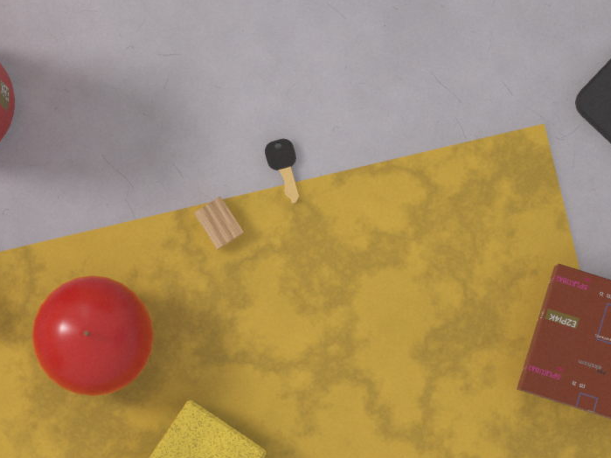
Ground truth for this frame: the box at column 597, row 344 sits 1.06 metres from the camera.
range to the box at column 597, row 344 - 1.06 metres
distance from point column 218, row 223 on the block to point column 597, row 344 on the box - 0.19 metres
